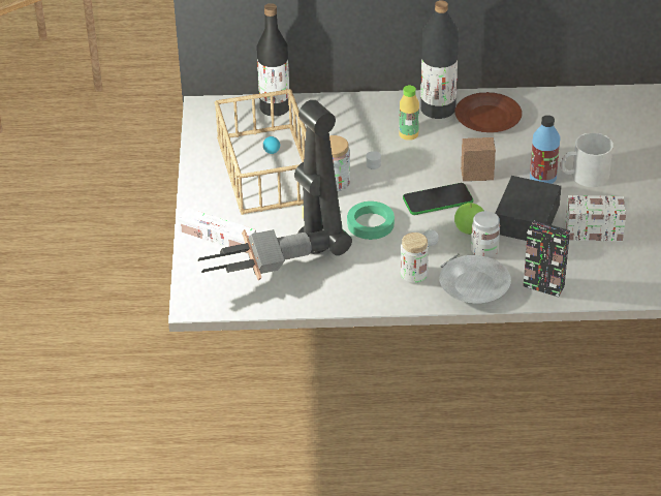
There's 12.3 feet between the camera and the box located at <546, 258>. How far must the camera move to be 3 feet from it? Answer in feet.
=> 9.3 feet
